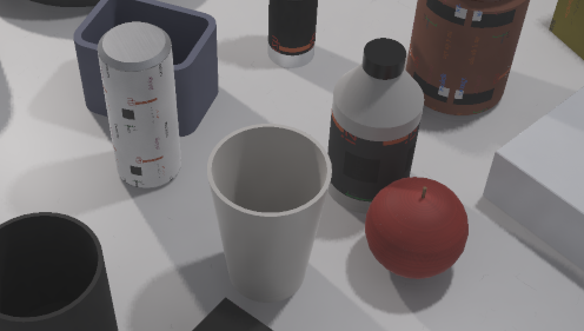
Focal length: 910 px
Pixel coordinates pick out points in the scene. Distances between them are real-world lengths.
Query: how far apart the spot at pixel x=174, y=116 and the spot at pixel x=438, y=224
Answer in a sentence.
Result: As the crow flies, the spot at pixel x=174, y=116 to the spot at pixel x=438, y=224 is 8.5 in.
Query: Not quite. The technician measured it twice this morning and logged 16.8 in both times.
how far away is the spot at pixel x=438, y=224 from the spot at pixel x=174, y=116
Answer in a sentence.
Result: A straight line from the spot at pixel x=174, y=116 to the spot at pixel x=438, y=224 would be 16.8 in long.
